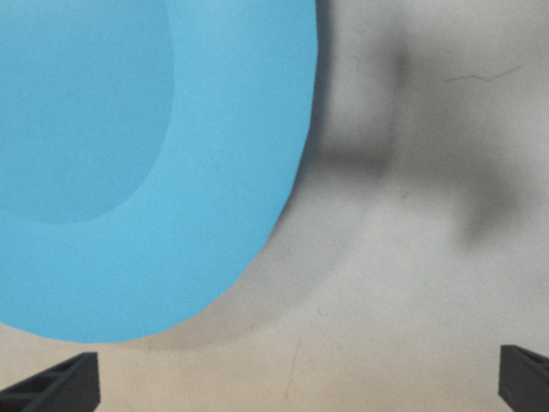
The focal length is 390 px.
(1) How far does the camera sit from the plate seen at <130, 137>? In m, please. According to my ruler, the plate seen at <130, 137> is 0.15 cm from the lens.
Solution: That 0.15 cm doesn't fit this picture. I'd estimate 0.151 m.
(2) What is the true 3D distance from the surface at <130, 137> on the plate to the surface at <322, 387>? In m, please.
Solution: 0.129 m
